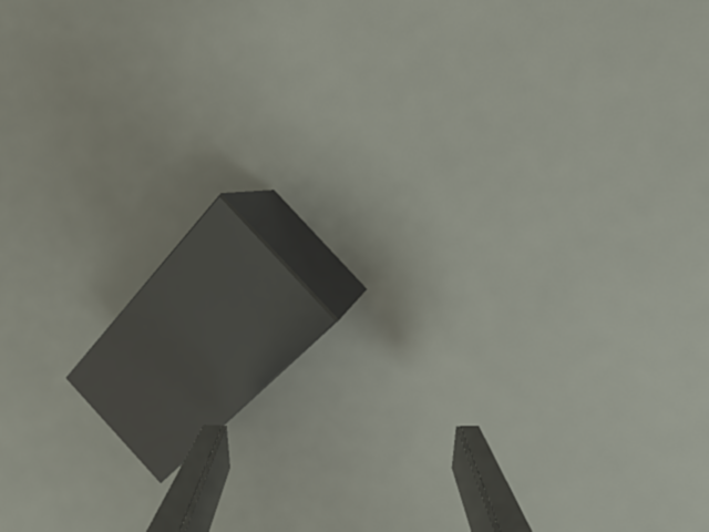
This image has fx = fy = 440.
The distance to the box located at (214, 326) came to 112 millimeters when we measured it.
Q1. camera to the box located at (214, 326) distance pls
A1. 112 millimeters

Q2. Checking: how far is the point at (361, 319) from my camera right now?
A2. 136 millimeters

